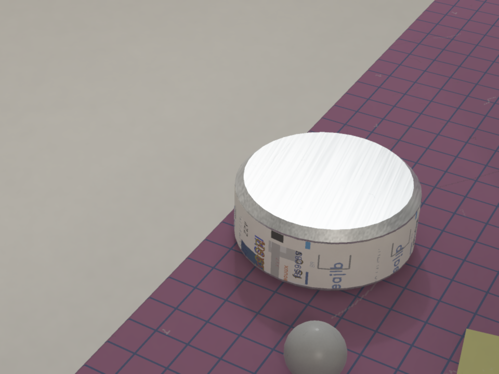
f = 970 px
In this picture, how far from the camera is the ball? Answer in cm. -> 37.5
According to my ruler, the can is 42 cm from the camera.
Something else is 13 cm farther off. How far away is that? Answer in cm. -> 55
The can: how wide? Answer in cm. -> 8.1
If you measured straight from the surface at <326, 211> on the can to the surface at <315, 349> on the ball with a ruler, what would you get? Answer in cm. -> 7.2
